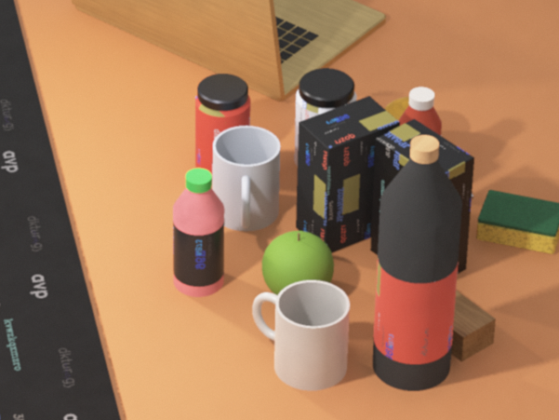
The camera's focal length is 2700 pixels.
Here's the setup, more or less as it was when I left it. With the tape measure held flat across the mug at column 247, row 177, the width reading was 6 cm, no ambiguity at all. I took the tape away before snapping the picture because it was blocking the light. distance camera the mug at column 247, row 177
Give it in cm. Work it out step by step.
Real span = 6.0 cm (your figure)
Edge pixels: (213, 178), (279, 178)
Span in pixels = 279 - 213 = 66 px
Distance from the camera = focal length * real span / span in pixels = 2700 * 6.0 / 66 = 245.5 cm
